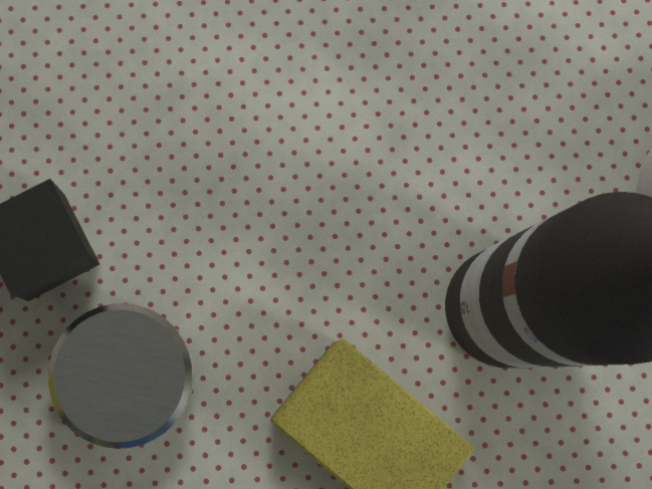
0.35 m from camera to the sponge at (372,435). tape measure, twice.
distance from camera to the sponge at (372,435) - 0.35 m
